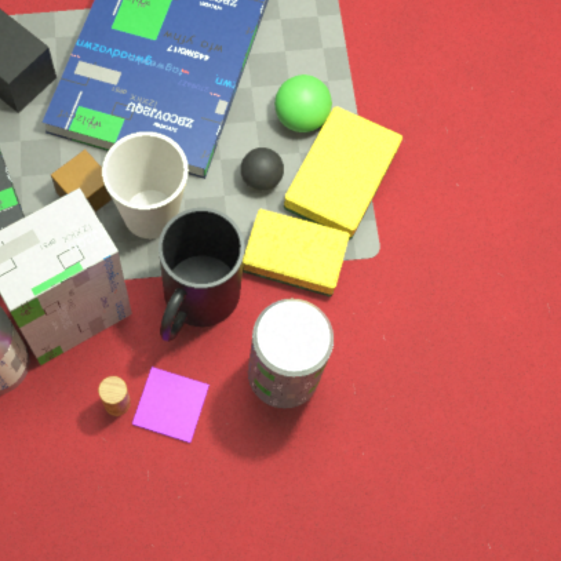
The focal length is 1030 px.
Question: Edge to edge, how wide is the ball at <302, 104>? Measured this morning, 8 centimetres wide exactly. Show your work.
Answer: Actual span = 8.0 cm (your figure)
Answer: 8.0 cm
